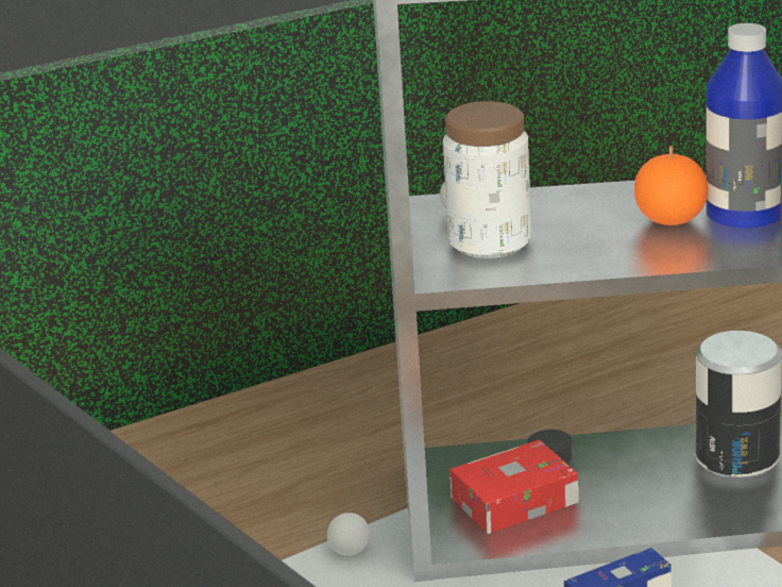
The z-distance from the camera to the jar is 1.55 m.
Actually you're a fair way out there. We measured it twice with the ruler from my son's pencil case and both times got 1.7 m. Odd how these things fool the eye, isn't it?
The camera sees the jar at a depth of 1.7 m.
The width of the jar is 0.07 m.
